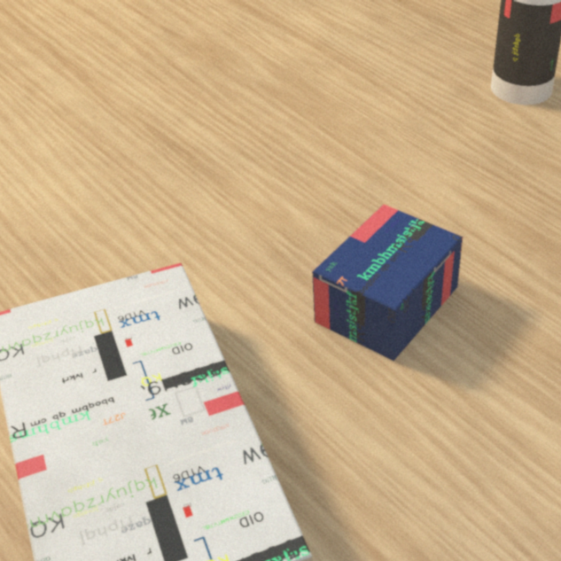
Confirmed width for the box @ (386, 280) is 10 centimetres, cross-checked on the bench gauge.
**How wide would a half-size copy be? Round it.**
5 centimetres

